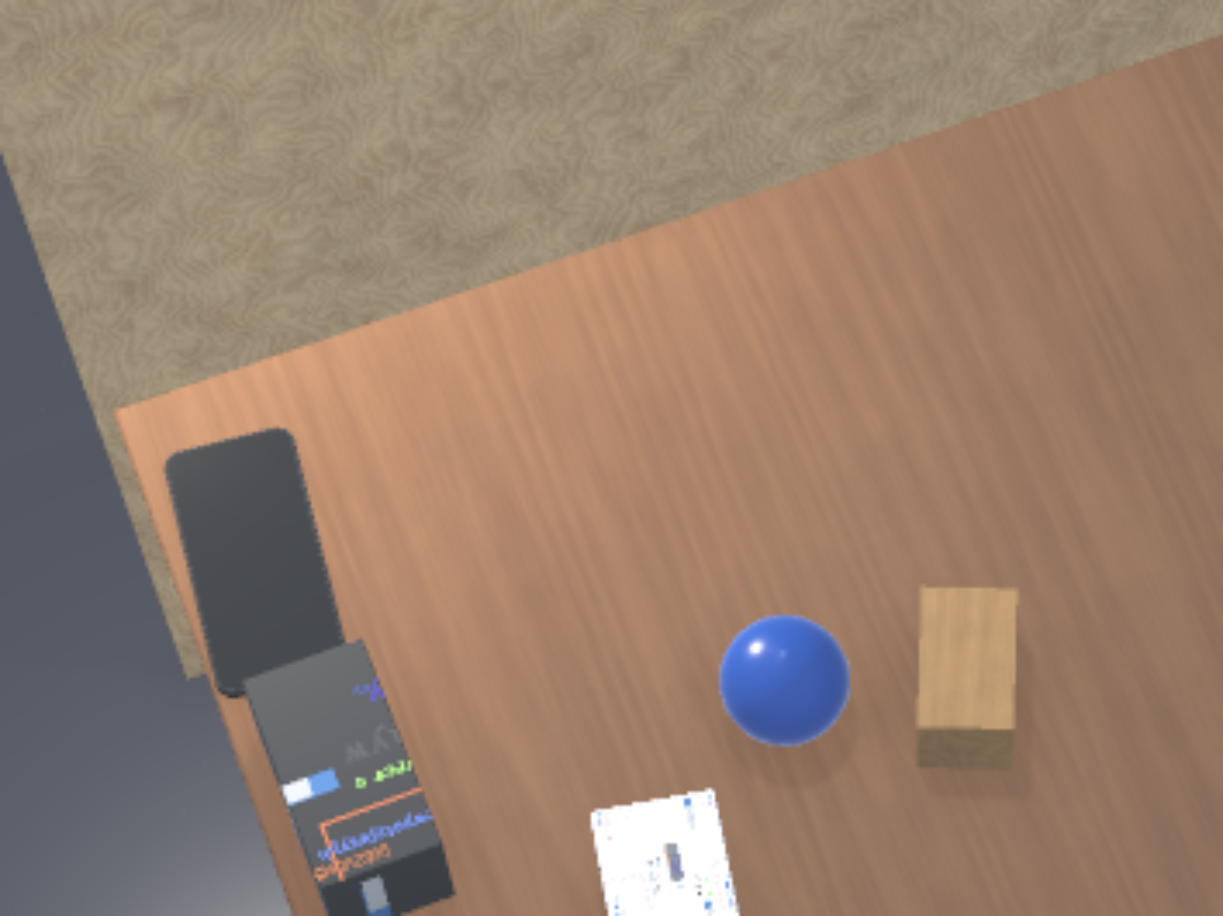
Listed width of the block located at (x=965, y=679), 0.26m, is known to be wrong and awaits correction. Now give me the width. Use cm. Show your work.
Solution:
Depth ≈ 240.7 cm
Edge pixels: (920, 679), (1013, 679)
Apparent size = 1013 − 920 = 93 px
Focal length ≈ 4530 px
Physical size = depth × apparent size ÷ focal length = 240.7 × 93 ÷ 4530 = 4.9 cm
